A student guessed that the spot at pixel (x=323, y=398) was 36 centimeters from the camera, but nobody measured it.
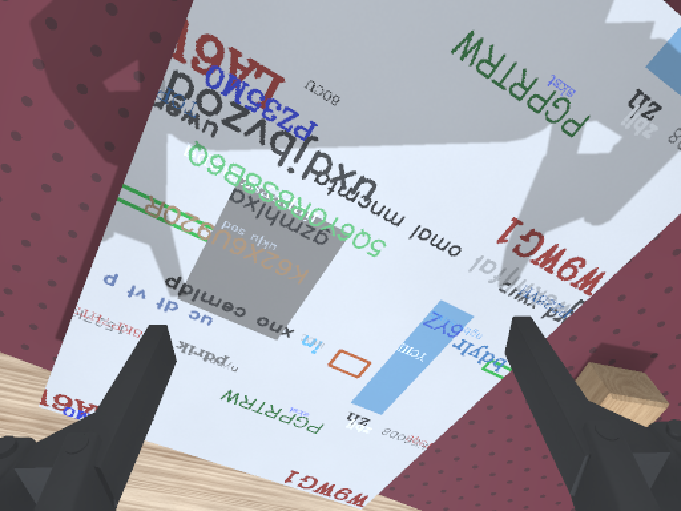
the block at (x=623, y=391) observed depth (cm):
18.8
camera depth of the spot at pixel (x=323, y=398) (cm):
17.6
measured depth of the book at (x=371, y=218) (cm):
13.6
